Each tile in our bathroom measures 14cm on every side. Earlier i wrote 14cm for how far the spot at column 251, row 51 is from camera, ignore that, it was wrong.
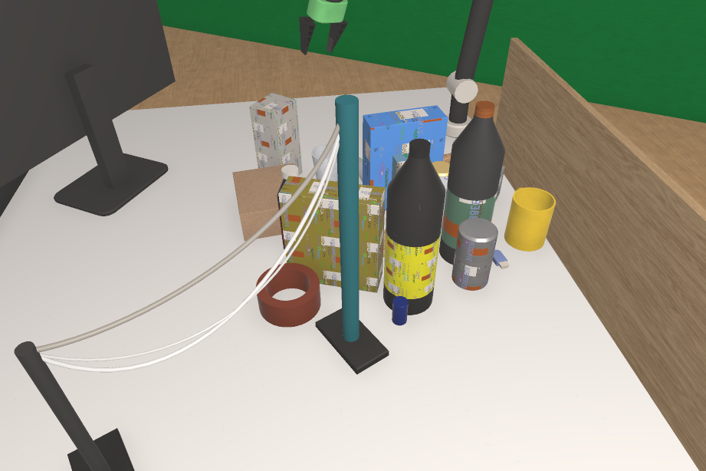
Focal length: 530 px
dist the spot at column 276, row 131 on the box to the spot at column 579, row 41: 245cm
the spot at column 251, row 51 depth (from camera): 380cm
